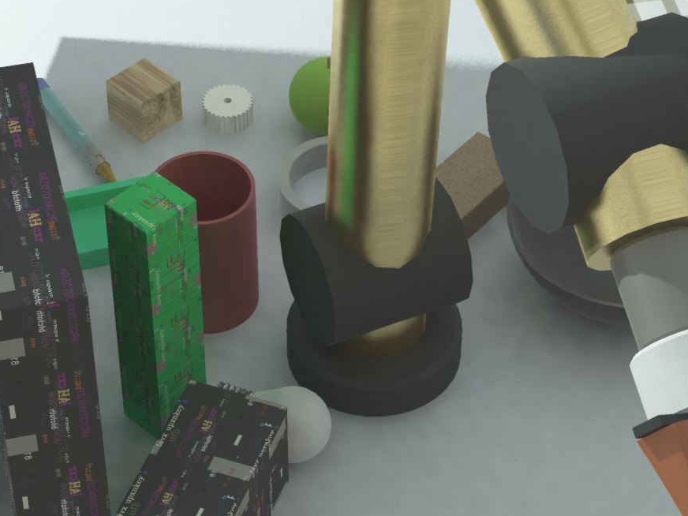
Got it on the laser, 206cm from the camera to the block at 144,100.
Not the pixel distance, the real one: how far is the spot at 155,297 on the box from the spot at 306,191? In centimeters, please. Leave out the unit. 34
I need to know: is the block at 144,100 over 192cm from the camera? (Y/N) Y
